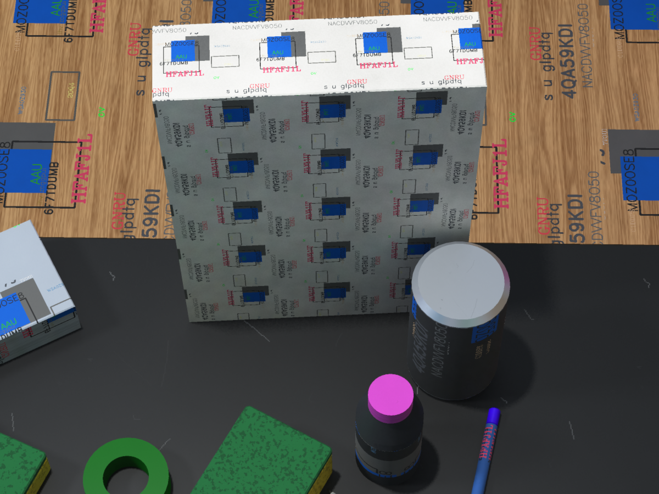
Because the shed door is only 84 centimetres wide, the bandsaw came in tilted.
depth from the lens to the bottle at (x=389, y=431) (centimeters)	117.9
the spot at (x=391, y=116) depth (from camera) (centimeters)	108.8
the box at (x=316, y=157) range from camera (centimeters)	112.5
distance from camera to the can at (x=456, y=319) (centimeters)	117.5
